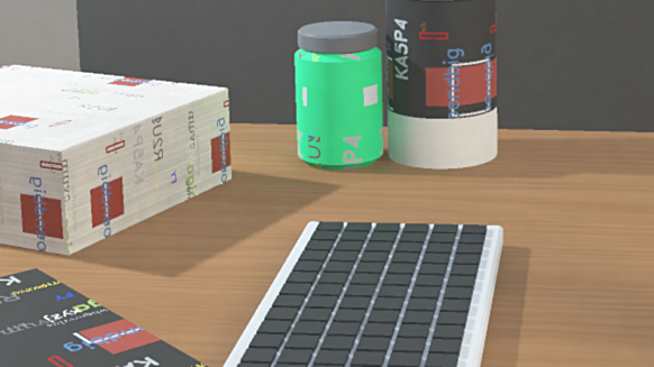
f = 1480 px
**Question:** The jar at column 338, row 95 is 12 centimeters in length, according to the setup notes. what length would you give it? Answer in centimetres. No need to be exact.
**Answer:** 12 centimeters

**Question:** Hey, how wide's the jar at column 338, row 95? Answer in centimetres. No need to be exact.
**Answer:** 7 centimeters

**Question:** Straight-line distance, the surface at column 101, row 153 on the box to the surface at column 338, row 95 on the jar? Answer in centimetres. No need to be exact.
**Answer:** 22 centimeters

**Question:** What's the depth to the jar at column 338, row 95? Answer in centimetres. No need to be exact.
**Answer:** 117 centimeters

